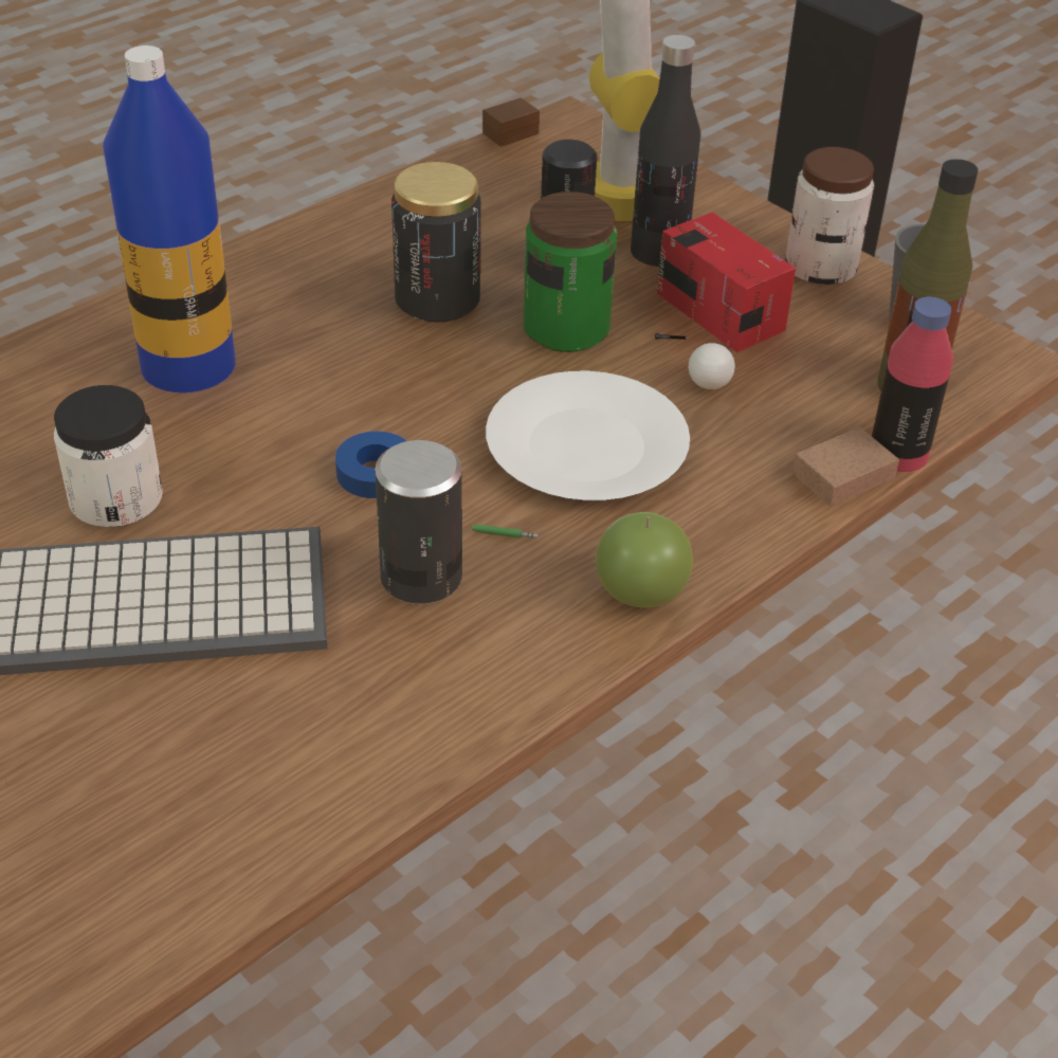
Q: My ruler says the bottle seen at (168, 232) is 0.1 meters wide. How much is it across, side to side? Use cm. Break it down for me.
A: True size = 10.0 cm, as given
Answer: 10.0 cm
